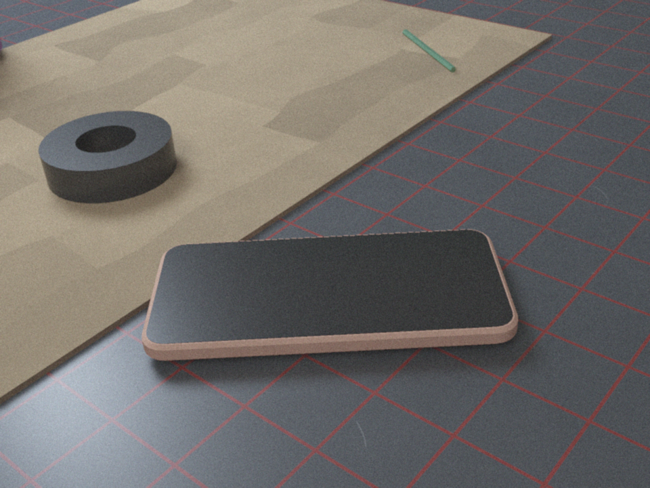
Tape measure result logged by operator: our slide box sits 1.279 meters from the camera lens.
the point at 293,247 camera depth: 0.347 meters
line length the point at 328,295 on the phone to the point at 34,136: 0.247 meters
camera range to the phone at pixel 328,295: 0.317 meters
